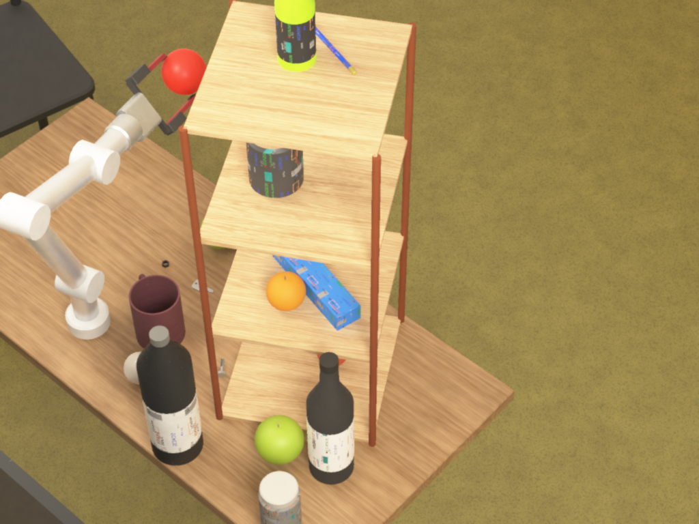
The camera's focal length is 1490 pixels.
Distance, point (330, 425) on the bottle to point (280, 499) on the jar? About 0.14 m, straight-line.
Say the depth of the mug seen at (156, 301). 2.67 m.
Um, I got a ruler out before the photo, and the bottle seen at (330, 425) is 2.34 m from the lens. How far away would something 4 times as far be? It works out to 9.36 m.
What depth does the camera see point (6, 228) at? 2.33 m.
